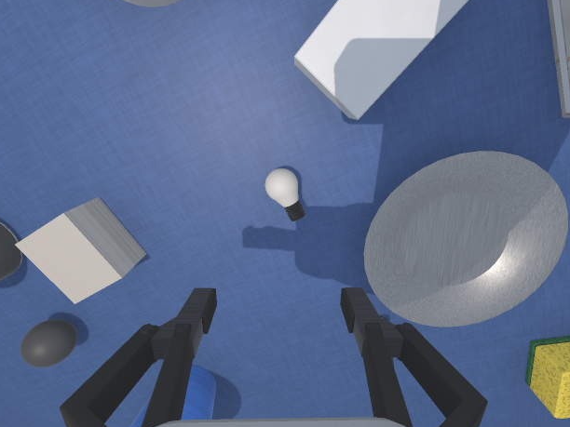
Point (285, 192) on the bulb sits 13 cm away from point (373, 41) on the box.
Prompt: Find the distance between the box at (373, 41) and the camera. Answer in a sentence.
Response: The depth is 19.5 cm.

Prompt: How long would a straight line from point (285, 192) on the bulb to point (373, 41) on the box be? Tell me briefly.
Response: 13 cm

